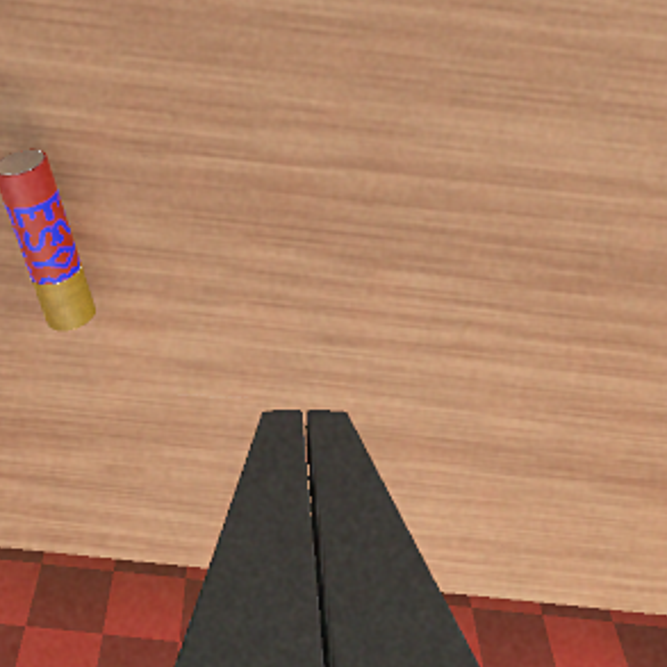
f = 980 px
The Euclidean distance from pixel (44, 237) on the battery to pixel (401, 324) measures 10 centimeters.
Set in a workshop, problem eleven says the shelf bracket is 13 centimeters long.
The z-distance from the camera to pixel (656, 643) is 74 centimeters.
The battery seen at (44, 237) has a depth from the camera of 25 centimeters.
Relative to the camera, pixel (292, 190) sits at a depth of 26 centimeters.
